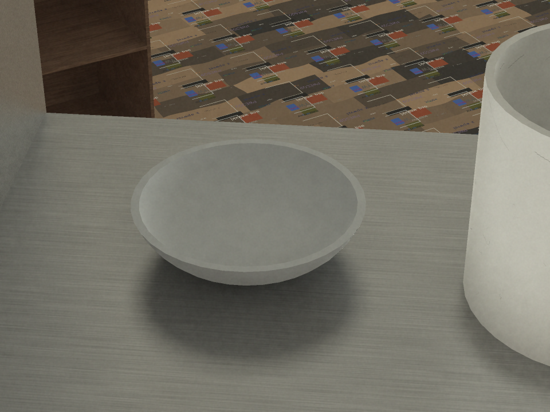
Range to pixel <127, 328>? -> approx. 443 millimetres
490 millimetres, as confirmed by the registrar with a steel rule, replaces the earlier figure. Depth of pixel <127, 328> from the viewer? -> 490 millimetres
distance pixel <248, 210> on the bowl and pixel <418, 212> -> approx. 72 millimetres
